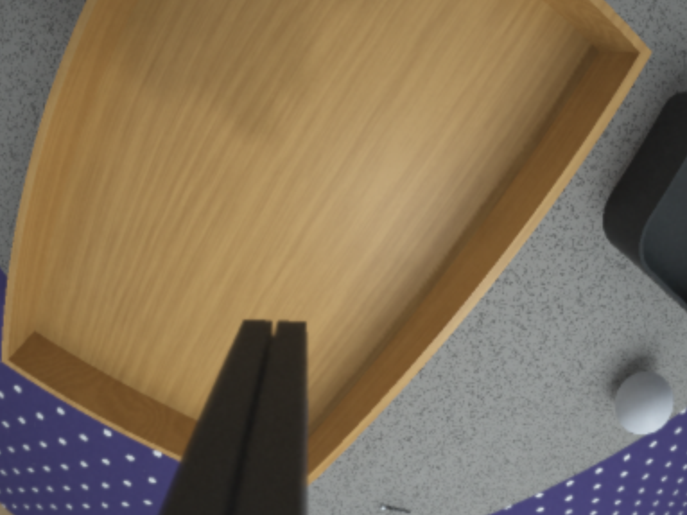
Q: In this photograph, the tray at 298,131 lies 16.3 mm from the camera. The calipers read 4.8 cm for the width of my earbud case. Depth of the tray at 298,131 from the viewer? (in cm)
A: Roughly 16.3 cm. The 16.3 mm figure must have the wrong number or unit.
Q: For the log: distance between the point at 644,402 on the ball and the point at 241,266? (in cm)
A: approx 23.4 cm
